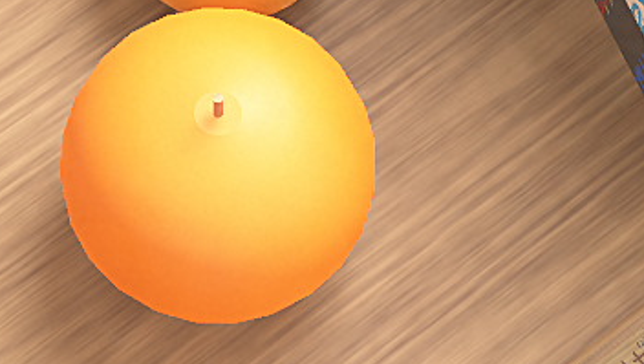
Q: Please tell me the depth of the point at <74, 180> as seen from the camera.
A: Roughly 61.5 centimeters
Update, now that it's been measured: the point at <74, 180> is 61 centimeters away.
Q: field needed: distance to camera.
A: 61 centimeters
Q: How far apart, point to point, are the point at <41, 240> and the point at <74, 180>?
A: Roughly 5.5 centimeters
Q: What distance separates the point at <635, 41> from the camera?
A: Roughly 66.9 centimeters
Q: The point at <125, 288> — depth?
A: Roughly 61.8 centimeters
